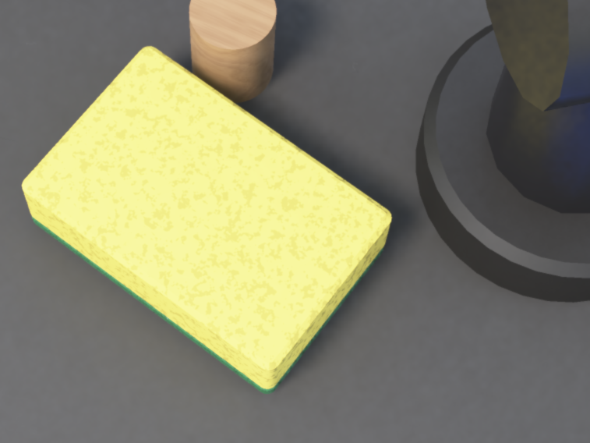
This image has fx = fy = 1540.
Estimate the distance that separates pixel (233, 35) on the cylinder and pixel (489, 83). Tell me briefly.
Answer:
Just about 9.7 centimeters.
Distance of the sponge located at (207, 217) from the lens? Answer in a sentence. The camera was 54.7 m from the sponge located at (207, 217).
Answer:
Roughly 54.7 centimeters. The 54.7 m figure must have the wrong number or unit.
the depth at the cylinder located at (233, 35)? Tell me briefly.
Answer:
56.2 centimeters.
